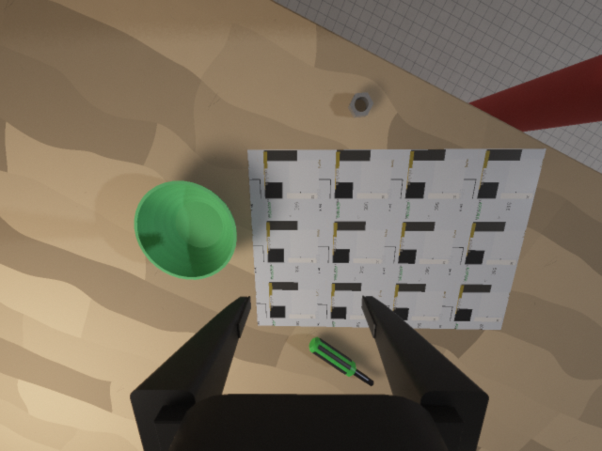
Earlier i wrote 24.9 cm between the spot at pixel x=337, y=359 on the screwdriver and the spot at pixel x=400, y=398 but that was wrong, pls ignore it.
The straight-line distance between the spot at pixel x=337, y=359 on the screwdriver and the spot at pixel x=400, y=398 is 24.4 cm.
